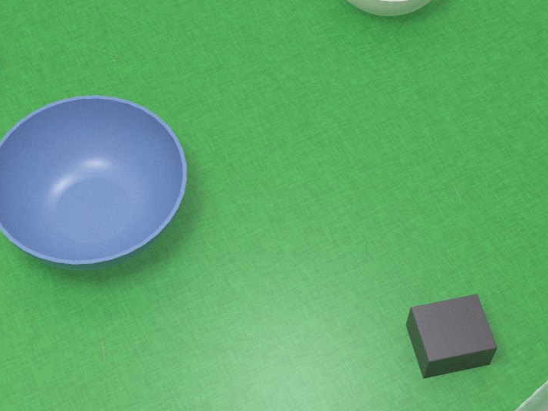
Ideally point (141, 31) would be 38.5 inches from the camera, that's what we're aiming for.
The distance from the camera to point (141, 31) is 37.8 inches.
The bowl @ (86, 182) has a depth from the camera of 34.4 inches.
